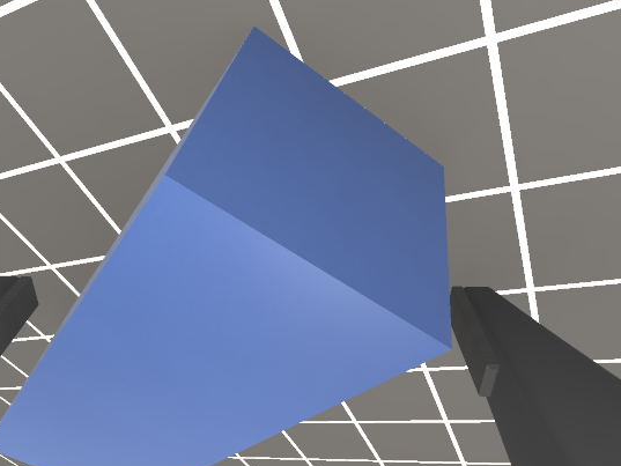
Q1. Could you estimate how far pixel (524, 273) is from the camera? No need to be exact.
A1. About 0.1 meters

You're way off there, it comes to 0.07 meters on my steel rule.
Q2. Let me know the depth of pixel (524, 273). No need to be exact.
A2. 0.07 meters

